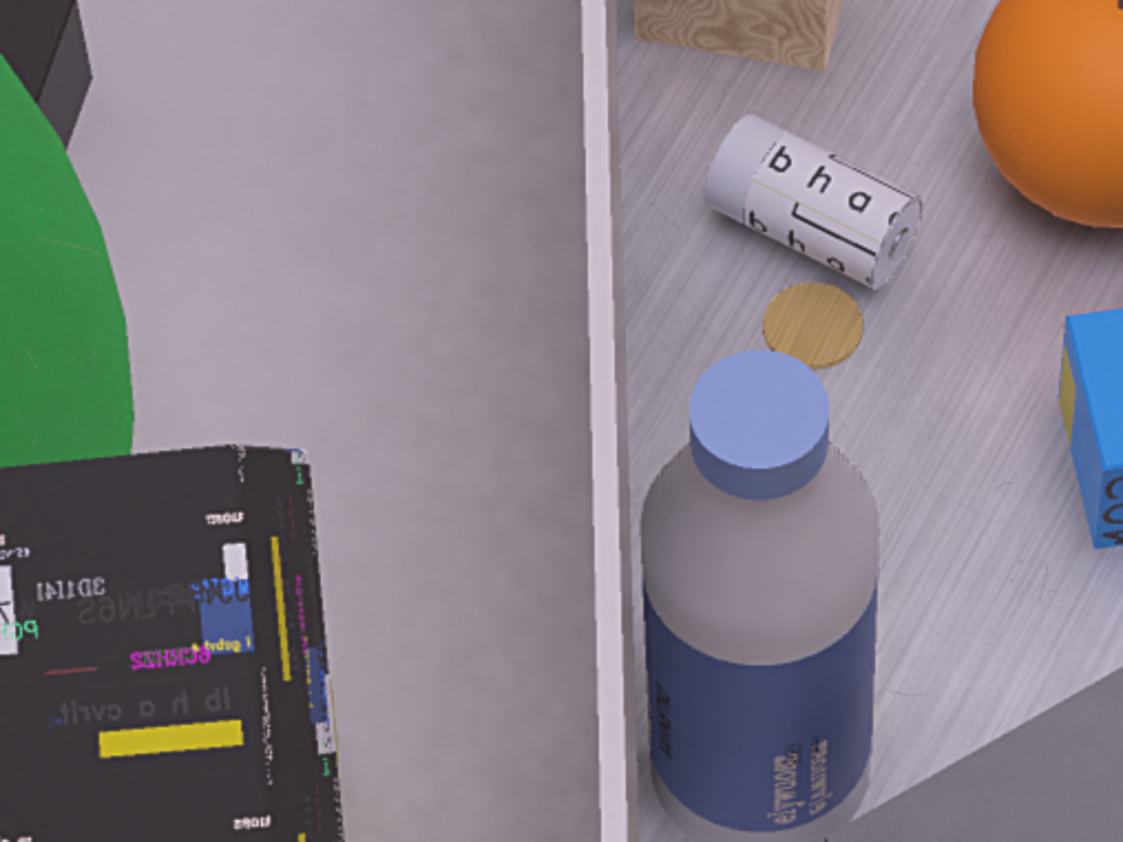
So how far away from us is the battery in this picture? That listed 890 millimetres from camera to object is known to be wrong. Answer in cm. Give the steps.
True span: about 5.4 cm
Endpoints: (716, 152), (908, 248)
Span in pixels = sqrt((908 - 716)^2 + (248 - 152)^2) = 215 px
Focal length: about 4940 px
Depth = focal length * true span / span in pixels = 4940 * 5.4 / 215 = 124.1 cm
